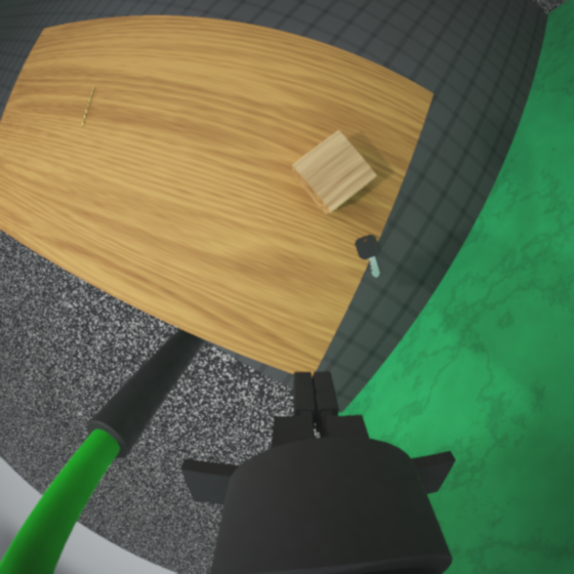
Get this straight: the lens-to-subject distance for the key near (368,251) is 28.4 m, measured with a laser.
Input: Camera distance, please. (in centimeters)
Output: That 28.4 m doesn't fit this picture. I'd estimate 28.4cm.
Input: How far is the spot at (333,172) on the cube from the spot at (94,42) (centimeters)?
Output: approx. 42.1cm
